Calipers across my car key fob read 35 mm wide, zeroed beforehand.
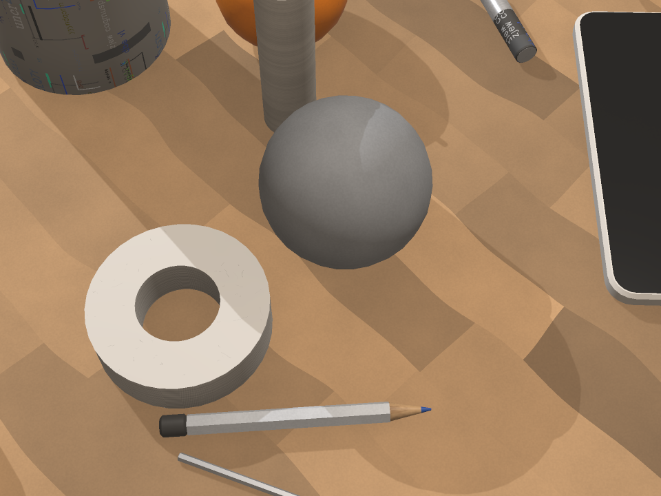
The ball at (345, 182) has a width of 65 mm.
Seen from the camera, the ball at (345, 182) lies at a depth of 353 mm.
